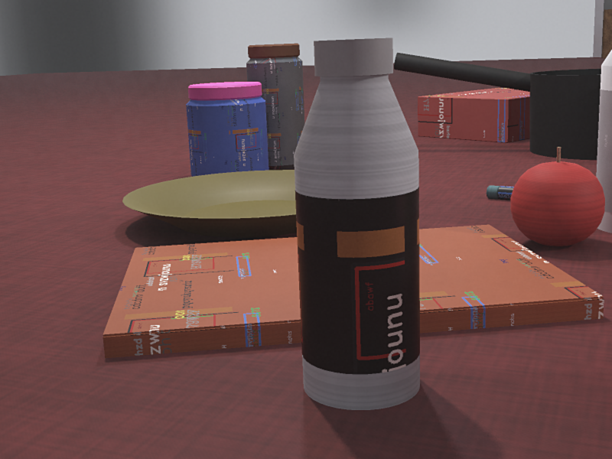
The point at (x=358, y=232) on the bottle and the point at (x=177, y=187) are 442 mm apart.
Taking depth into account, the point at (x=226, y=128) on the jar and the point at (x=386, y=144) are 543 mm apart.
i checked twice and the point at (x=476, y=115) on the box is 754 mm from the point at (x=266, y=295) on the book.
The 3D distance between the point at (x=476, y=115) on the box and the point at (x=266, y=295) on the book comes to 754 mm.
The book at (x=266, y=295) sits 418 mm from the camera.
